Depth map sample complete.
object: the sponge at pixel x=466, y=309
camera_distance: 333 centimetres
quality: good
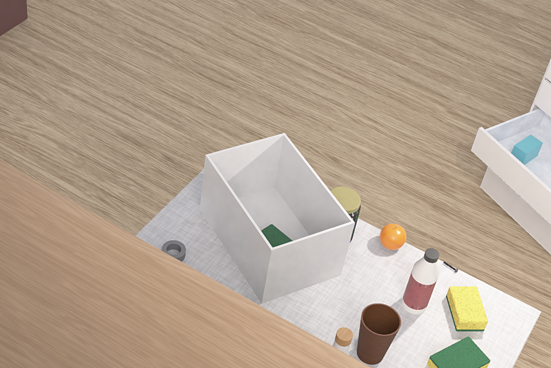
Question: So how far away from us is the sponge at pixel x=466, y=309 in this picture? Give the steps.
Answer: Distance from the camera = 333.0 cm (from the question)
So the depth is 333.0 cm.
